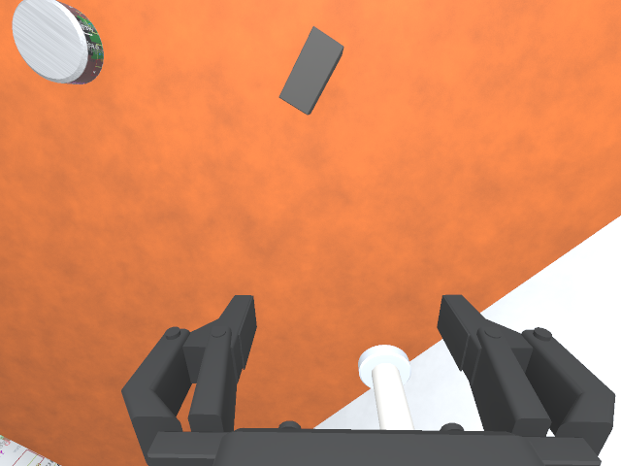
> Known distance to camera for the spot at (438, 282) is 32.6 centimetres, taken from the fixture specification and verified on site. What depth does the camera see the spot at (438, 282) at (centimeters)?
Measured from the camera, the spot at (438, 282) is 32.6 centimeters away.
